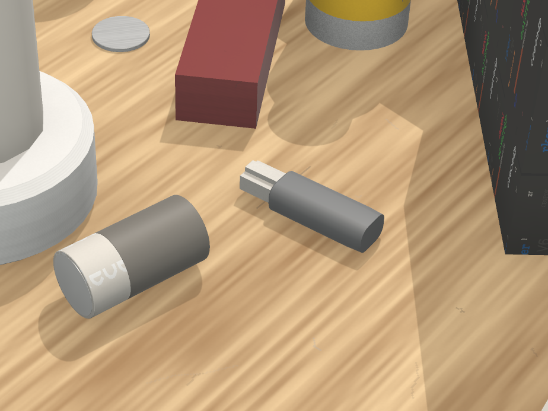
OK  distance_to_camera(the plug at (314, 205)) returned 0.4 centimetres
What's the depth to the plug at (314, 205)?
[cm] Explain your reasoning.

0.4 centimetres can't be right, so I'll go by the picture.
Physical size ≈ 1.7 cm
Edge pixels: (301, 224), (320, 183)
Apparent size = √((320 - 301)² + (224 - 183)²) = 45 px
Focal length ≈ 1420 px
Depth = focal length × physical size / apparent size = 1420 × 1.7 / 45 = 53.6 cm
